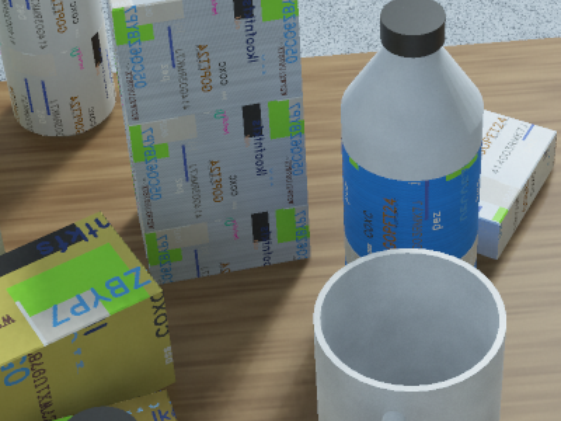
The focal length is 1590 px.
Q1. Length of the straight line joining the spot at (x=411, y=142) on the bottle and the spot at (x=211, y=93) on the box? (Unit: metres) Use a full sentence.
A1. Going straight from the spot at (x=411, y=142) on the bottle to the spot at (x=211, y=93) on the box covers 0.105 meters.

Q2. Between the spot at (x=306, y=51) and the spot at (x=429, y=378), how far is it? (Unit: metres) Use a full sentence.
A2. The distance from the spot at (x=429, y=378) to the spot at (x=306, y=51) is 1.695 meters.

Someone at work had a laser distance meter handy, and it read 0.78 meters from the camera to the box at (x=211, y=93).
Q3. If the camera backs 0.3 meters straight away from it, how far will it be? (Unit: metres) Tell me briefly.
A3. That would be 1.08 meters.

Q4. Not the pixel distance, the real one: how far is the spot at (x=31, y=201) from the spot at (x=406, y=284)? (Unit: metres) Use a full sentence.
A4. The vector from the spot at (x=31, y=201) to the spot at (x=406, y=284) has a length of 0.267 meters.

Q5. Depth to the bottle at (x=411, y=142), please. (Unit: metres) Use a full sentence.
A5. The camera sees the bottle at (x=411, y=142) at a depth of 0.744 meters.

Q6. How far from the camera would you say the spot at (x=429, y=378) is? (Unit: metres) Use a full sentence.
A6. Along the camera's viewing axis, the spot at (x=429, y=378) is 0.792 meters out.

